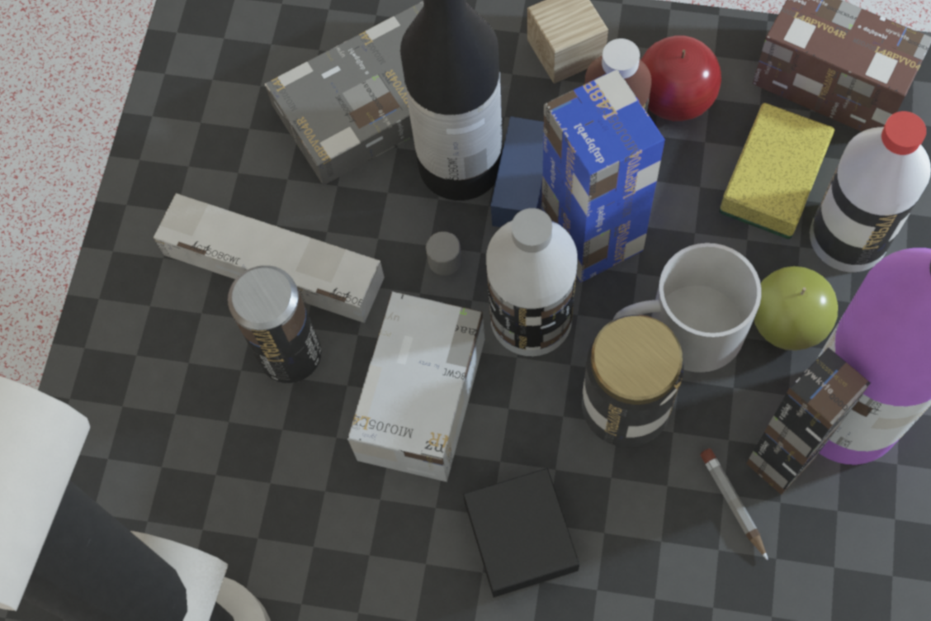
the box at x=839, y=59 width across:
5 inches
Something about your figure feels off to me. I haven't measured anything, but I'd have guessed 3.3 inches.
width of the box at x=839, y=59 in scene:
5 inches
